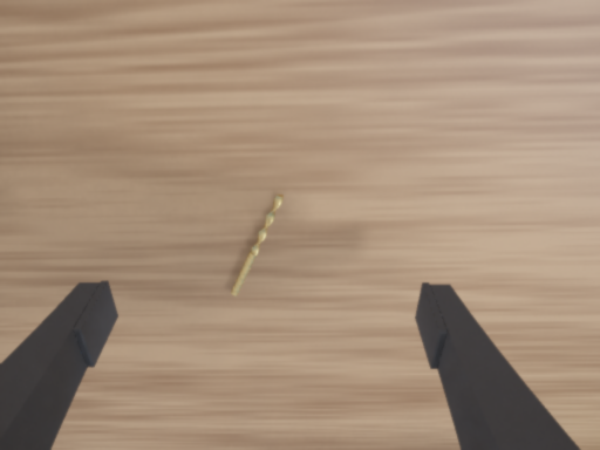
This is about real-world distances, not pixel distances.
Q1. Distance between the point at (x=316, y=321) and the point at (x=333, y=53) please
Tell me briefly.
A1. Estimated: 12.2 cm.

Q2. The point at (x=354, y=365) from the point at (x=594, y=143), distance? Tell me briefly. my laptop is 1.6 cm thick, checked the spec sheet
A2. It comes to 14.5 cm.

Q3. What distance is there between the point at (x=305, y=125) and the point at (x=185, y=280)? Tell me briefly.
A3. It's about 9 cm.

